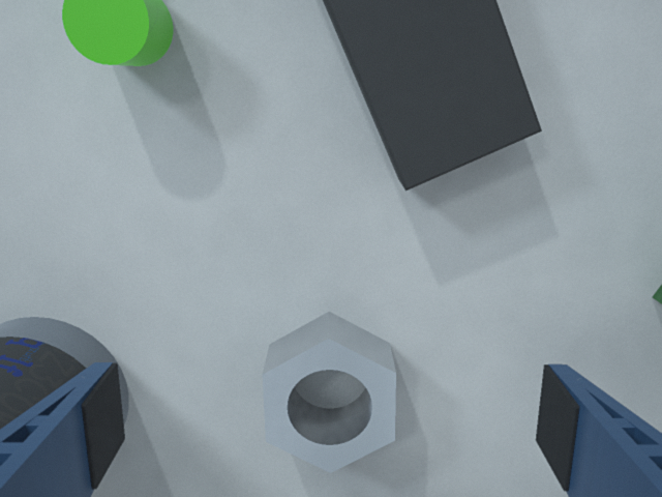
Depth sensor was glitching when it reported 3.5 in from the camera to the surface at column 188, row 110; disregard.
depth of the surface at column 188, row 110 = 6.8 in
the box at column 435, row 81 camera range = 5.9 in
